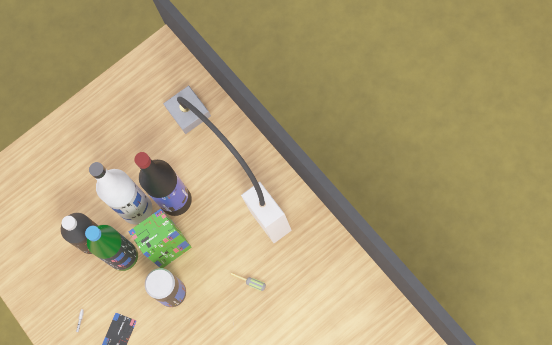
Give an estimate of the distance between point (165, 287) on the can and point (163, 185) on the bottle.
Around 0.7 ft.
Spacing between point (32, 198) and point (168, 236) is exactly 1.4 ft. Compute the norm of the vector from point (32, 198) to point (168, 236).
1.4 ft.
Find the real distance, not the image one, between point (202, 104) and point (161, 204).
Around 0.9 ft.
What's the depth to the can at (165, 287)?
Around 6 ft.
